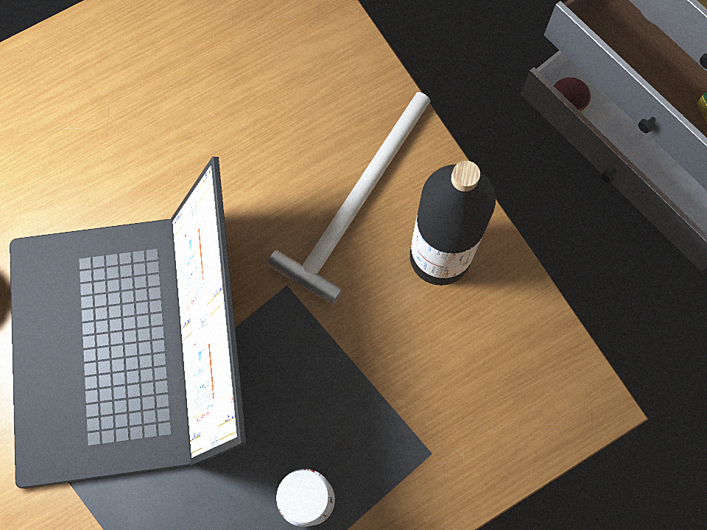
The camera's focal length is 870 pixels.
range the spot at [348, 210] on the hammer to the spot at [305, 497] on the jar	421 mm
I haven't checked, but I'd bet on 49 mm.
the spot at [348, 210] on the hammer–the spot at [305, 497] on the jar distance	421 mm
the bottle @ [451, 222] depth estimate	1004 mm
